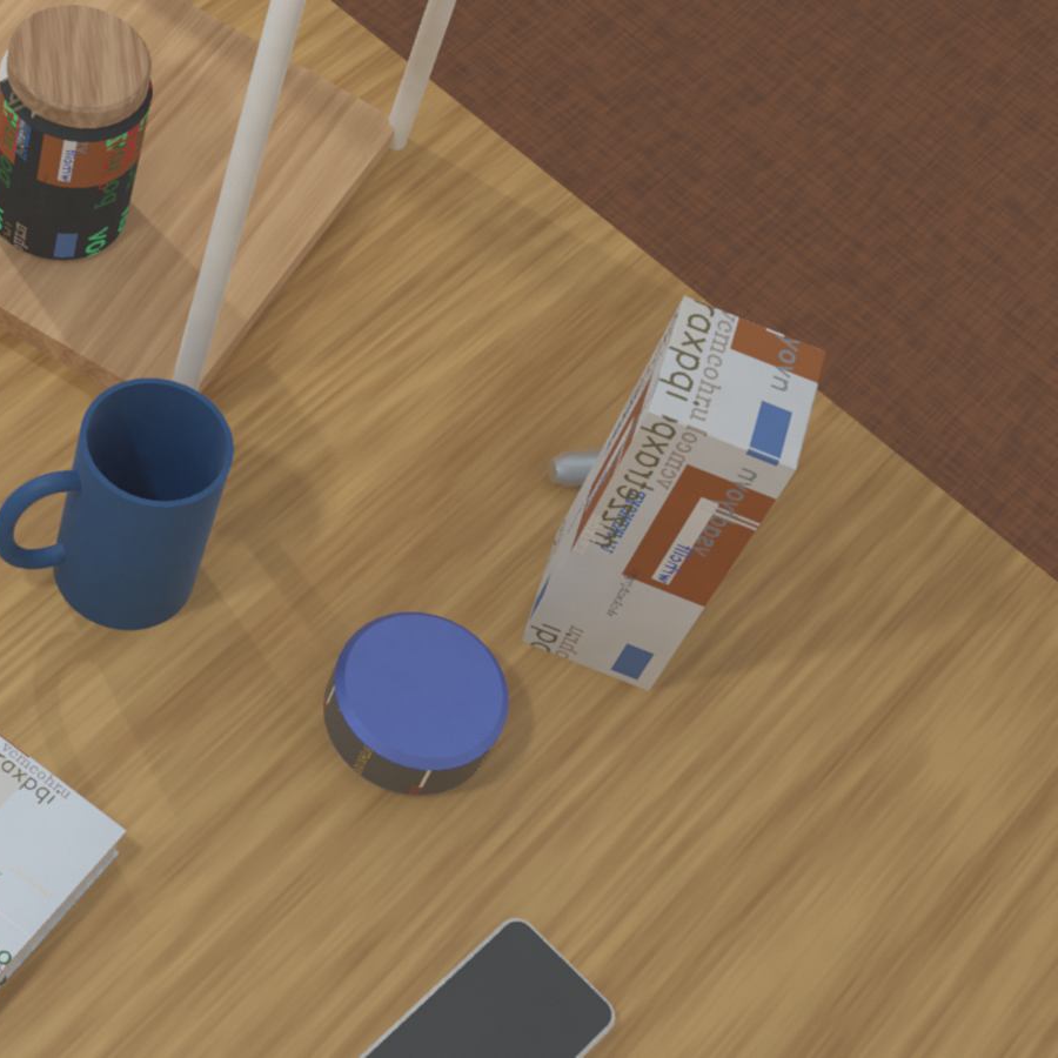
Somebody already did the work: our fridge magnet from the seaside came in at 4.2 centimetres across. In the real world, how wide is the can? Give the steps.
Depth ≈ 113.9 cm
Edge pixels: (336, 664), (494, 743)
Size in pixels = √((494 − 336)² + (743 − 664)²) = 177 px
Focal length ≈ 2420 px
Real size = depth × size in pixels / focal length = 113.9 × 177 / 2420 = 8.3 cm
